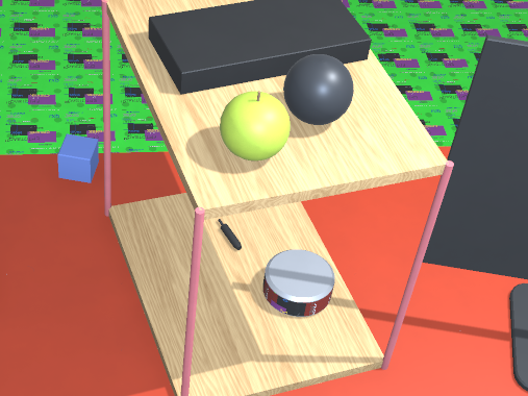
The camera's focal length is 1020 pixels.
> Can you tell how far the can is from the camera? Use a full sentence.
The range from the camera to the can is 47.9 inches.
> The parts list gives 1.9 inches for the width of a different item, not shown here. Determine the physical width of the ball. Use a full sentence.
The width across the ball works out to 2.6 inches.
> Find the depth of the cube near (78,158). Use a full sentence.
The camera sees the cube near (78,158) at a depth of 52.5 inches.
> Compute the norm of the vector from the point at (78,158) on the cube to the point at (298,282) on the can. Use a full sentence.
Between the point at (78,158) on the cube and the point at (298,282) on the can, the distance is 13.5 inches.
